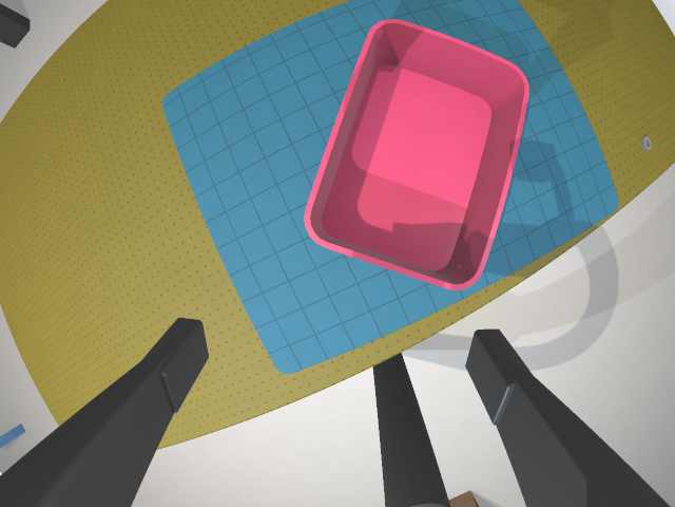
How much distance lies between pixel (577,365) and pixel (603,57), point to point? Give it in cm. 127.2 centimetres
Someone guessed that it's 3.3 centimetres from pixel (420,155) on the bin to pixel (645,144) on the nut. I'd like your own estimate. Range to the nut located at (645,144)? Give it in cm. 26.7 centimetres
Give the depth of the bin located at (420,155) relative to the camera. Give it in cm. 29.5 centimetres
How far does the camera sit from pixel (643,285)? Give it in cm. 101 centimetres
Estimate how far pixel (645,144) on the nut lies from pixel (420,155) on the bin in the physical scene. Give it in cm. 32.3 centimetres
